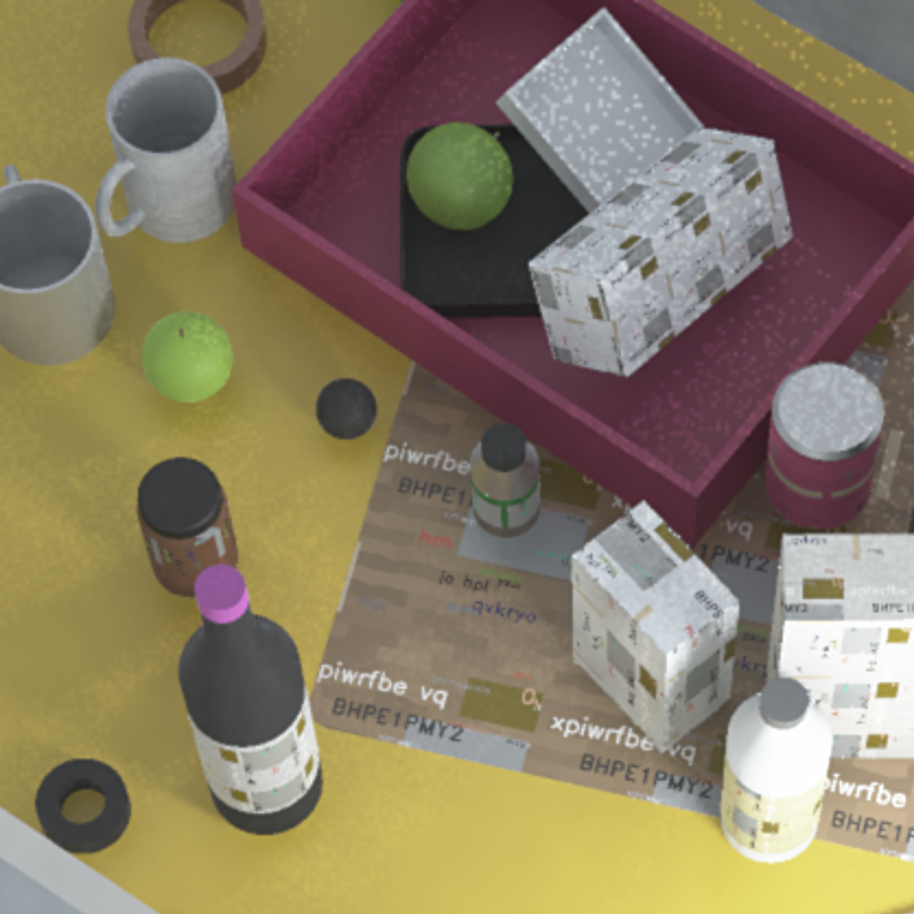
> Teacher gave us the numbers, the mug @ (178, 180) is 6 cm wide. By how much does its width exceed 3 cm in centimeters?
3 cm
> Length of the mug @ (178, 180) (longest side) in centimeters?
9 cm
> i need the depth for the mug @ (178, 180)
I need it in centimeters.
171 cm
